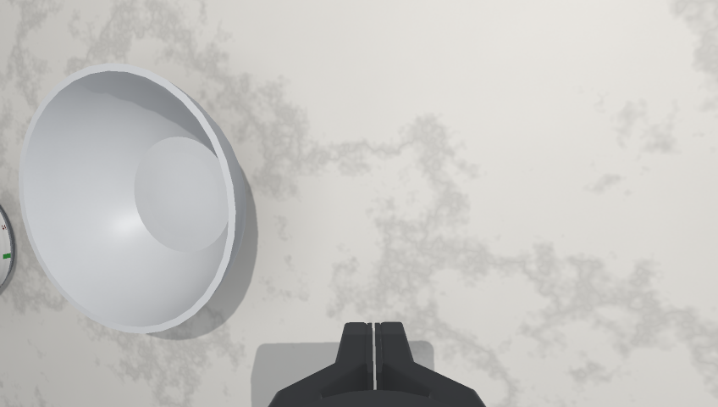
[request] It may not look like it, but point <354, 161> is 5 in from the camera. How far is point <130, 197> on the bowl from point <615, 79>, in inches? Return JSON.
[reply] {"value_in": 6.9}
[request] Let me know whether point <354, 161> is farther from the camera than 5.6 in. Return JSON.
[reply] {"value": false}
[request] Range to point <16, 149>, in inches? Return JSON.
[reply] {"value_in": 6.7}
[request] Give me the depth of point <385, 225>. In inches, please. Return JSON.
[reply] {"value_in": 5}
